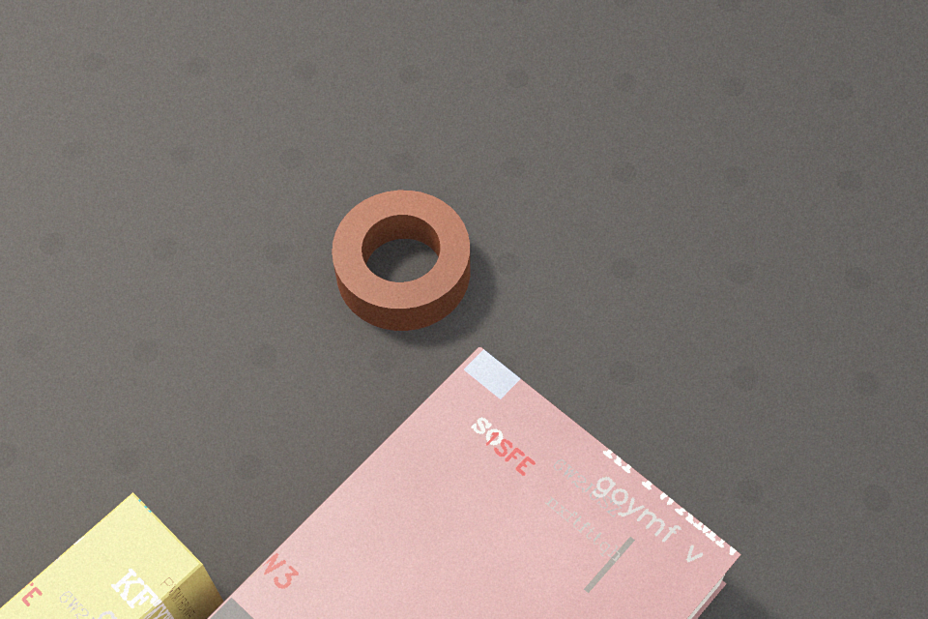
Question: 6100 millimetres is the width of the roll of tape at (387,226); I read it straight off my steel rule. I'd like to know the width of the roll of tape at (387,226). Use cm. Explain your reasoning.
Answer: 6100 millimetres can't be right, so I'll go by the picture.
Distance from the camera ≈ 56.5 cm
Endpoints: (334, 263), (469, 257)
Size in pixels = √((469 − 334)² + (263 − 257)²) = 135 px
Focal length ≈ 1400 px
Actual size = distance from the camera × size in pixels ÷ focal length = 56.5 × 135 ÷ 1400 = 5.4 cm
